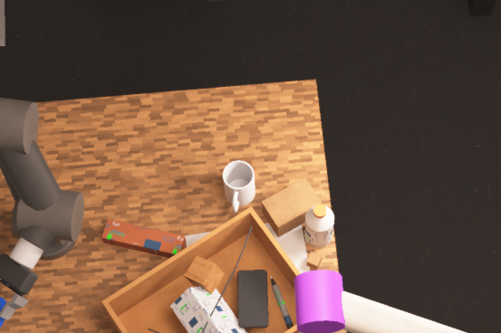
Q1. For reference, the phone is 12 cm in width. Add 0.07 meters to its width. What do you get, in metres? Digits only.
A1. 0.19

